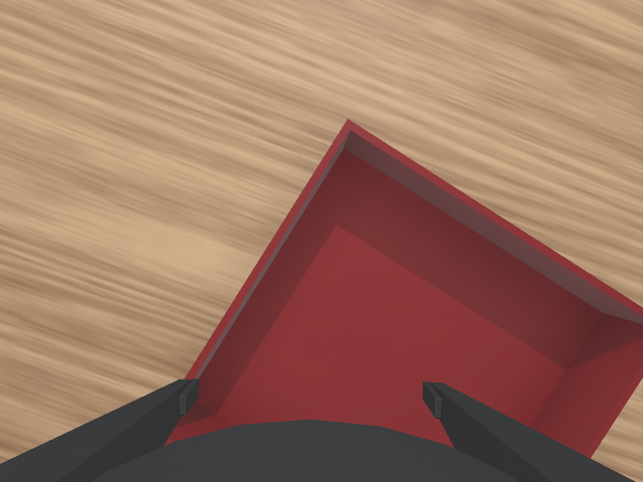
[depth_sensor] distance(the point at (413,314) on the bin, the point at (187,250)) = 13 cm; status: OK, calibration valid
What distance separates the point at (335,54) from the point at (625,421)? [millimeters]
263 mm
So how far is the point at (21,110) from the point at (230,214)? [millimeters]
126 mm
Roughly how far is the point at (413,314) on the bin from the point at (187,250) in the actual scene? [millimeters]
130 mm
